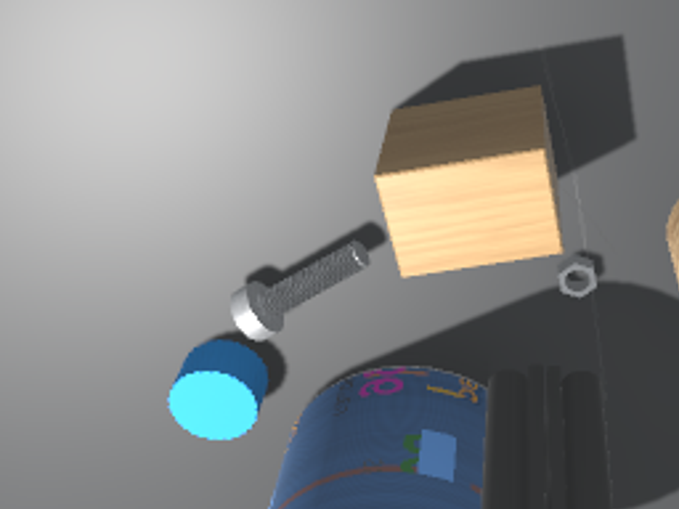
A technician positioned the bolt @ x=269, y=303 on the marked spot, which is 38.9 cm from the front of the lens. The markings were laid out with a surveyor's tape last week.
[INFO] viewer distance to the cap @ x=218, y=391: 40.6 cm.
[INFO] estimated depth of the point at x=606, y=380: 40.4 cm.
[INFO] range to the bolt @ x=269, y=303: 38.9 cm.
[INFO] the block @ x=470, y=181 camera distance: 31 cm.
